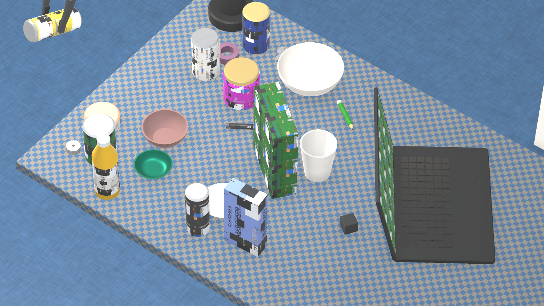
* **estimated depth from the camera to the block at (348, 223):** 4.61 meters
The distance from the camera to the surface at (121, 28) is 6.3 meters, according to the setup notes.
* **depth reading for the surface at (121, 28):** 6.3 meters
